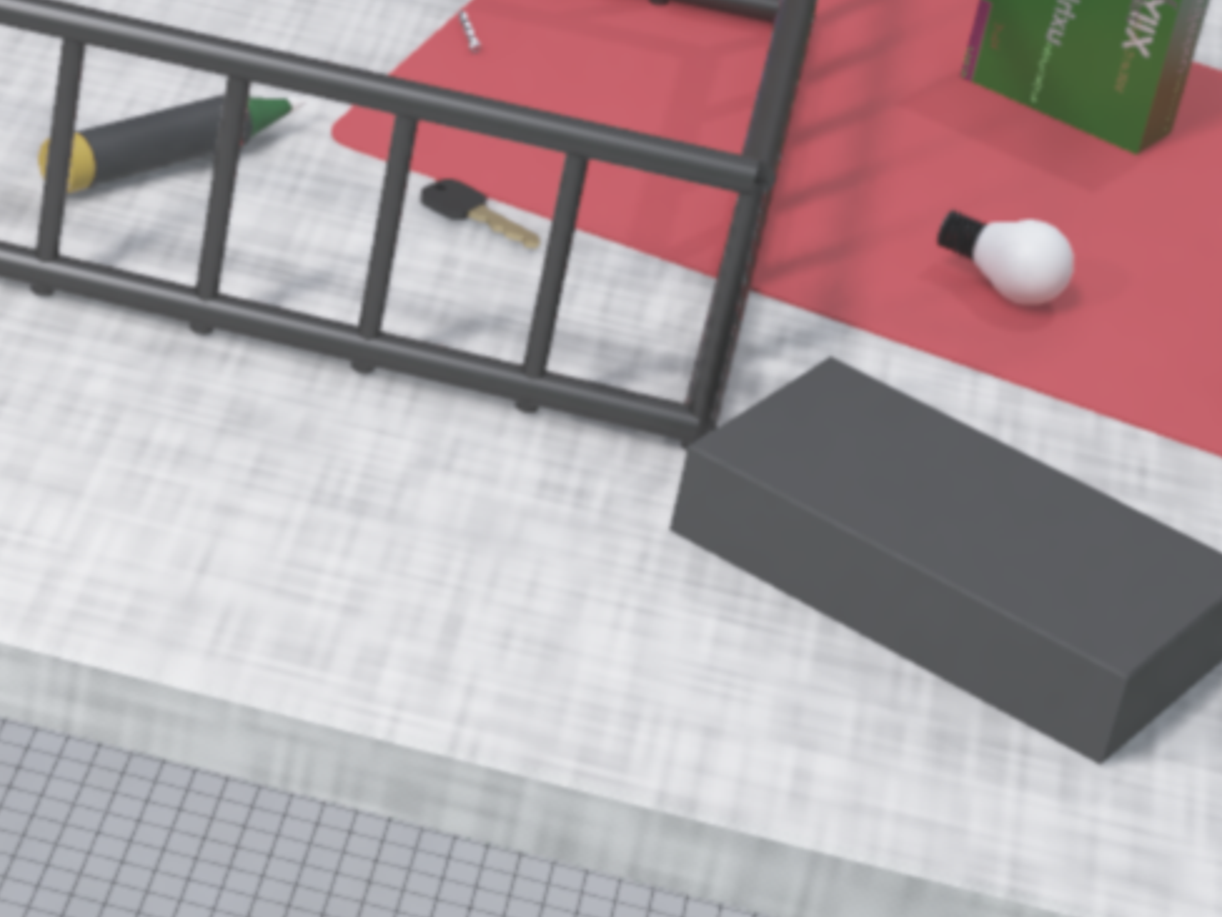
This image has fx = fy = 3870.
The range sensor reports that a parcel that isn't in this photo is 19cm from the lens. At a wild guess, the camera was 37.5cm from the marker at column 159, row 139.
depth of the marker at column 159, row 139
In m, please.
1.264m
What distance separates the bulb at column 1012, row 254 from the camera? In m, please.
1.249m
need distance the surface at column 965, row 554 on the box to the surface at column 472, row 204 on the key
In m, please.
0.247m
